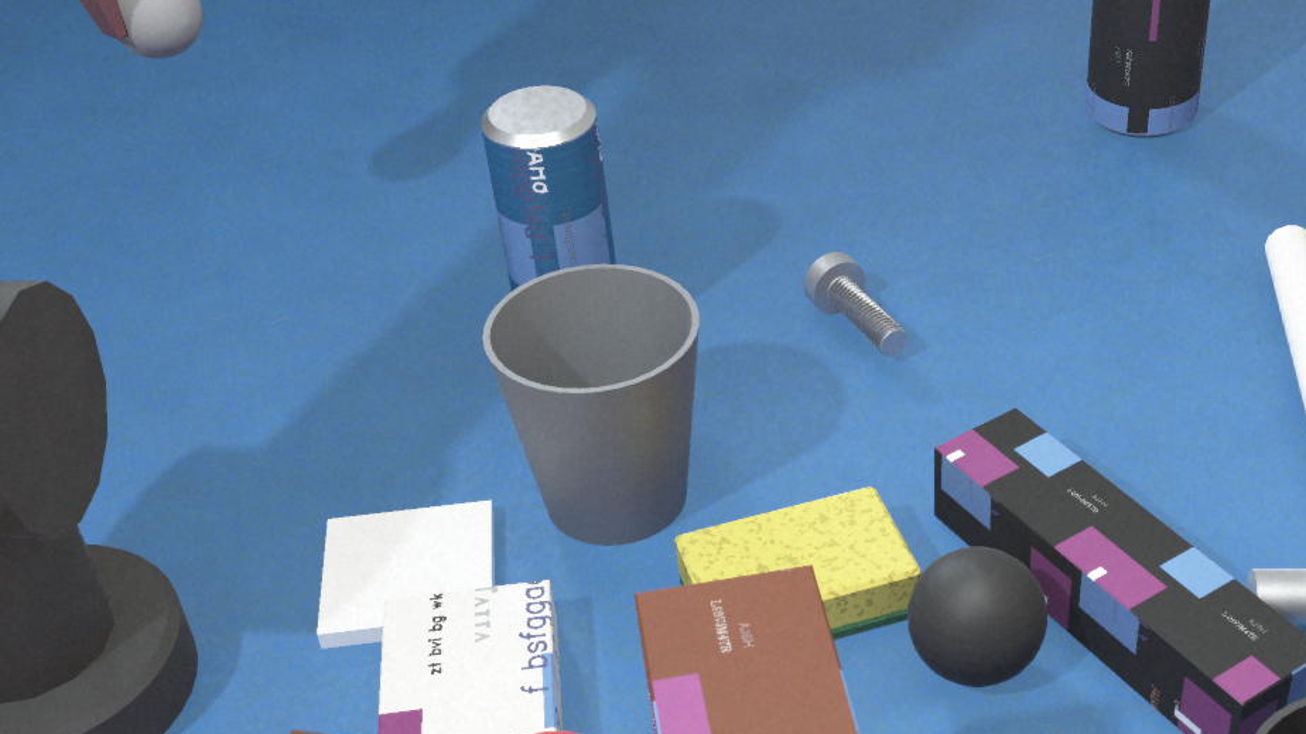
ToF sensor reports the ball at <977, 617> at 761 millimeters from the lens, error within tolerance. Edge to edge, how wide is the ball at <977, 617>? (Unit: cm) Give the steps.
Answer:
Distance from the camera = 76.1 cm (your figure)
Edges: (908, 617), (1046, 617)
Span in the image = 1046 - 908 = 138 px
Focal length: about 1820 px
Actual span = distance from the camera * span in the image / focal length = 76.1 * 138 / 1820 = 5.8 cm
